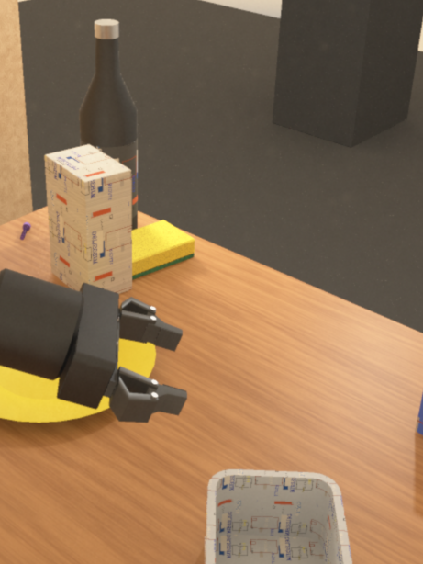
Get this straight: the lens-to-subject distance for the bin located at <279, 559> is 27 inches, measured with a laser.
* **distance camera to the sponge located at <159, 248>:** 41.8 inches.
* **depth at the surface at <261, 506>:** 27.2 inches.
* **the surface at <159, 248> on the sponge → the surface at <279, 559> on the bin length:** 18.6 inches.
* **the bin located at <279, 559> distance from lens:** 27 inches.
